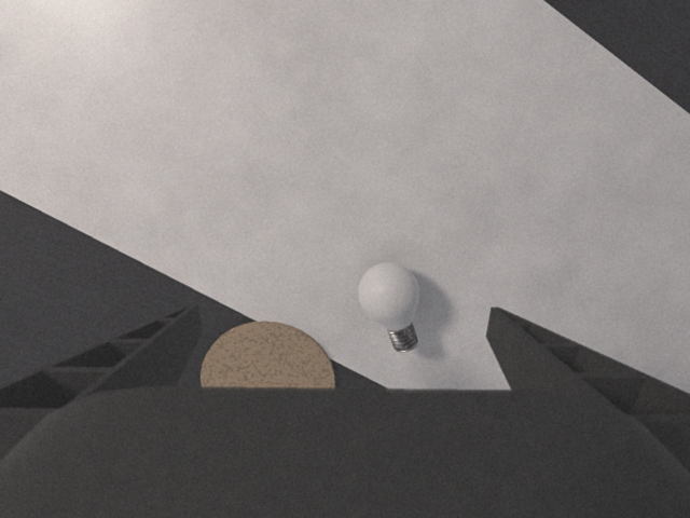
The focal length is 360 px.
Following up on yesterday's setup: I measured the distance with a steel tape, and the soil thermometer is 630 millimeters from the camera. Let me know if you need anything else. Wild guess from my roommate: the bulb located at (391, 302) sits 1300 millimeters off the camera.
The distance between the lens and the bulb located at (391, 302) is 203 millimeters.
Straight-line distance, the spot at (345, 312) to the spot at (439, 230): 82 millimeters.
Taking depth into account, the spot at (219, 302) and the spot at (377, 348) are 113 millimeters apart.
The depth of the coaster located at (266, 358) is 252 millimeters.
